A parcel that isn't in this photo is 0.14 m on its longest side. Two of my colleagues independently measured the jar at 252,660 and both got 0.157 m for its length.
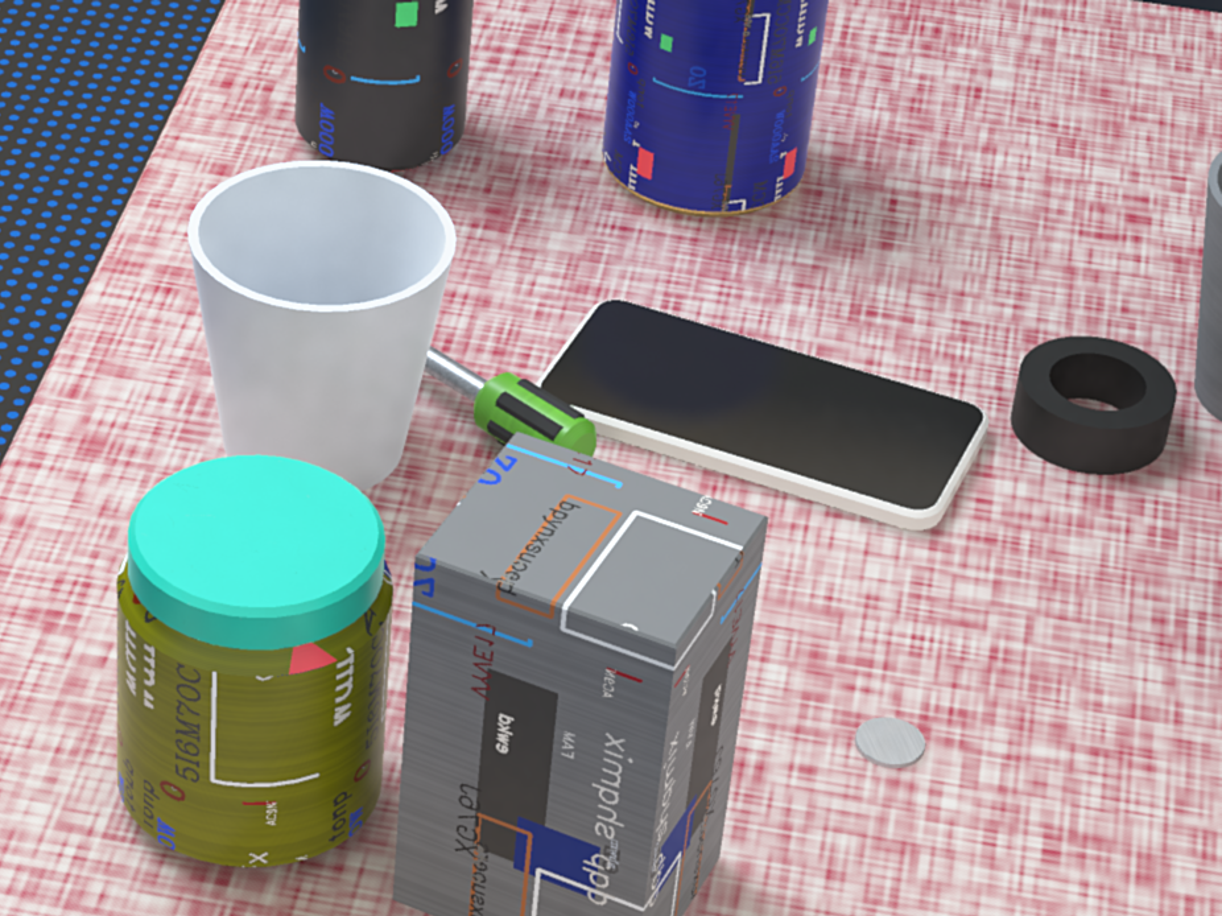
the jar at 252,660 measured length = 0.157 m
